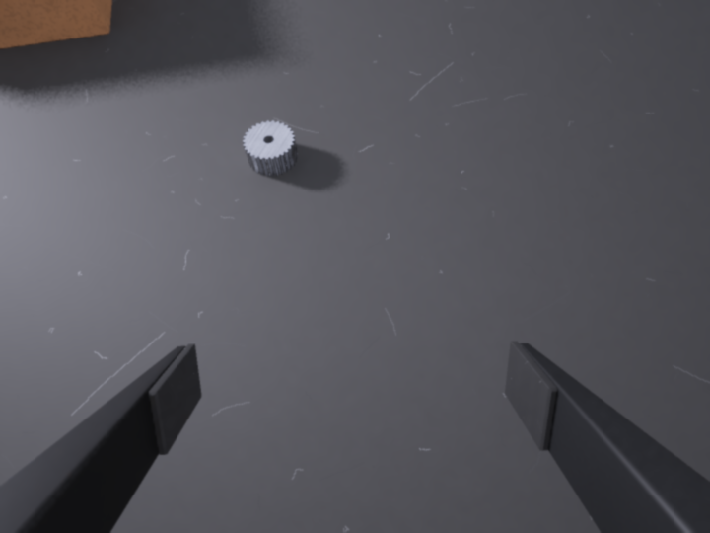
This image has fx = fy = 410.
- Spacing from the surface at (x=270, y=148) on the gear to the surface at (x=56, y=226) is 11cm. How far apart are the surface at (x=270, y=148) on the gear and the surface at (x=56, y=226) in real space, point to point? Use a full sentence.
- The Euclidean distance from the surface at (x=270, y=148) on the gear to the surface at (x=56, y=226) measures 11cm.
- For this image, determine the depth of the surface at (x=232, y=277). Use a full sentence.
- The surface at (x=232, y=277) has a depth from the camera of 18.5cm.
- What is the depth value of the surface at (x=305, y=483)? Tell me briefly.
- The scene depth at the surface at (x=305, y=483) is 14.6cm.
